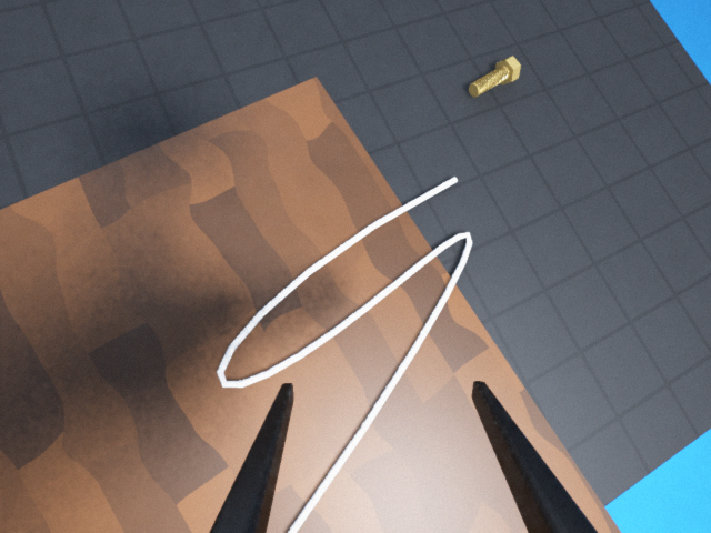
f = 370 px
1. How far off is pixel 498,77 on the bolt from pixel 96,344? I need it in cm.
36.5
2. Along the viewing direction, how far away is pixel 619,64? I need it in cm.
35.8
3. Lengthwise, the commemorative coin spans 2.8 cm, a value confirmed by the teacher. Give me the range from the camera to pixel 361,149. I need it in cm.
29.2
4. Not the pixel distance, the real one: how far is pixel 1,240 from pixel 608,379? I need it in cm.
43.5
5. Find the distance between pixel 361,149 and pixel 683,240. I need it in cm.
29
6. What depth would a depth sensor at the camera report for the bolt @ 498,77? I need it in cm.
31.4
